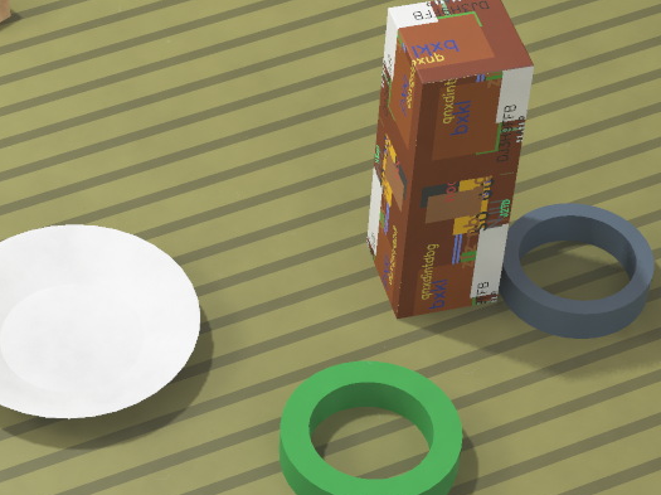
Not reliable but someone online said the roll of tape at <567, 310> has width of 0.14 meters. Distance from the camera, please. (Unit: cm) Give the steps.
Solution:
Physical size ≈ 9.4 cm
Edge pixels: (504, 259), (649, 283)
Size in the image = √((649 − 504)² + (283 − 259)²) = 147 px
Focal length ≈ 2210 px
Depth = focal length × physical size ÷ size in the image = 2210 × 9.4 ÷ 147 = 141.3 cm
